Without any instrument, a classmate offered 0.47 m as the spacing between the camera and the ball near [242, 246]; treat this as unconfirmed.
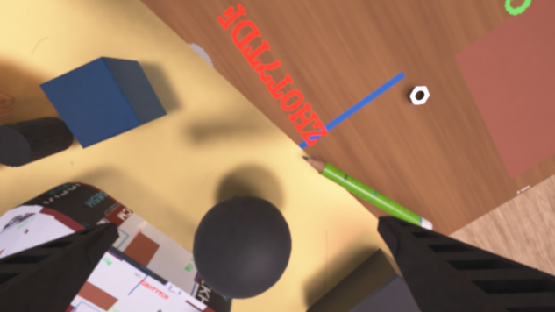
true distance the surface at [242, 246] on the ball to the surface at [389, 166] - 0.109 m
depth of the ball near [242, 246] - 0.117 m
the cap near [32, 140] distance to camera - 0.124 m
